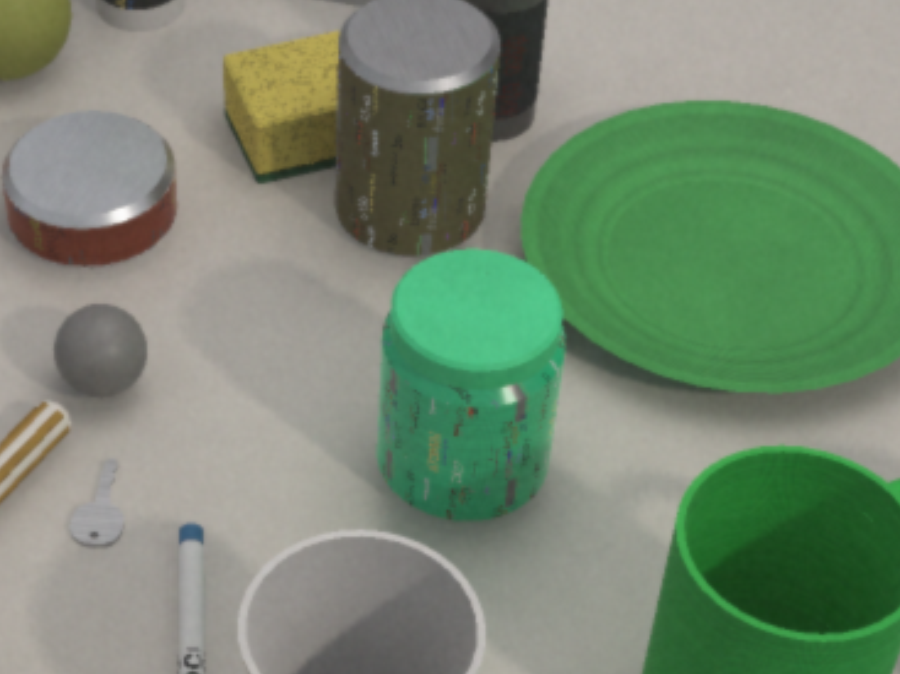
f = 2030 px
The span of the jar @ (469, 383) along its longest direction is 11 cm.
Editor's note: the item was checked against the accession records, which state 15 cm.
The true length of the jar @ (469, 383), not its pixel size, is 15 cm.
